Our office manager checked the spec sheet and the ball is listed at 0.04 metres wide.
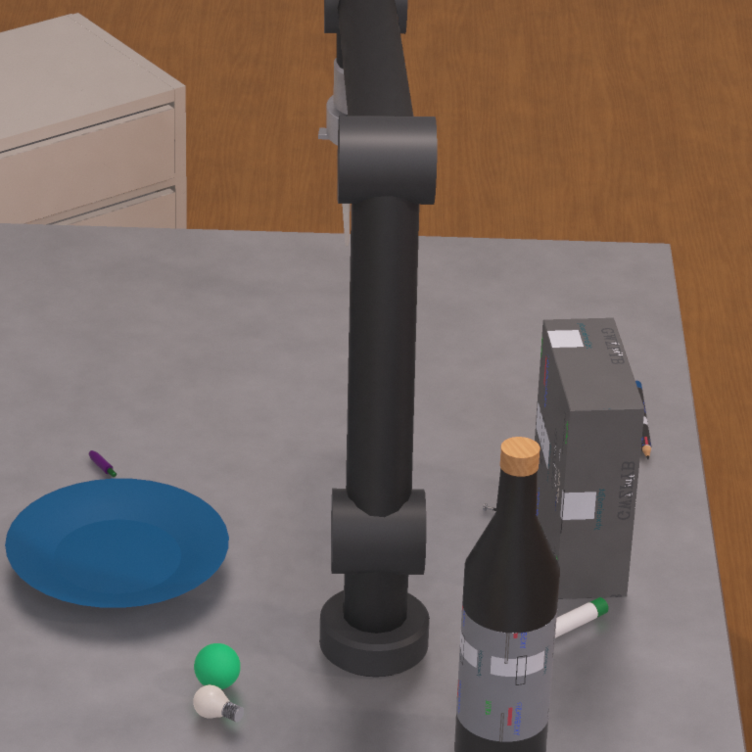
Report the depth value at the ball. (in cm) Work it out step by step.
Physical span = 4.0 cm (as stated)
Edges: (194, 666), (240, 666)
Apparent span = 240 - 194 = 46 px
Focal length: about 2800 px
Depth = focal length * physical span / apparent span = 2800 * 4.0 / 46 = 243.5 cm
